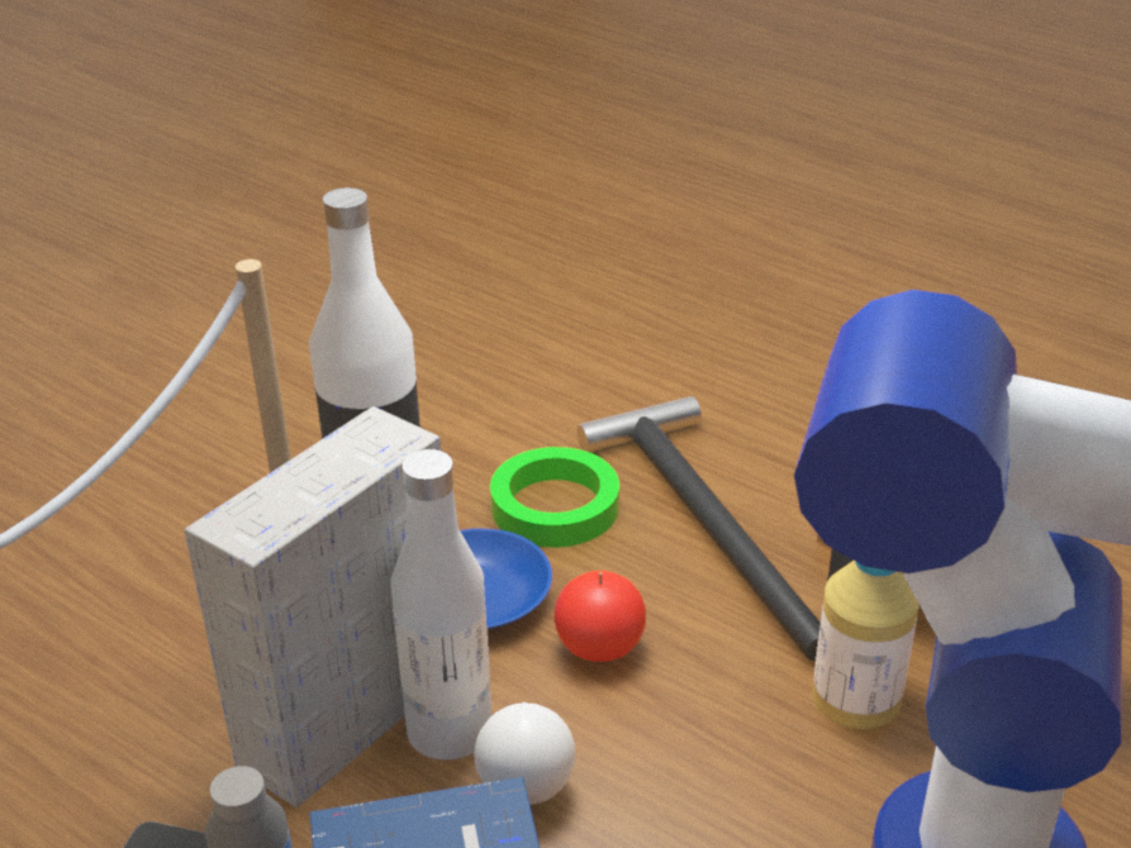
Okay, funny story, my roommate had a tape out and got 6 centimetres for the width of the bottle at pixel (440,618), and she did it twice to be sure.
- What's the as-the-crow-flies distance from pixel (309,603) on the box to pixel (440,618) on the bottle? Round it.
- About 9 centimetres.
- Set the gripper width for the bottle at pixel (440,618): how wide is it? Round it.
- 6 centimetres.
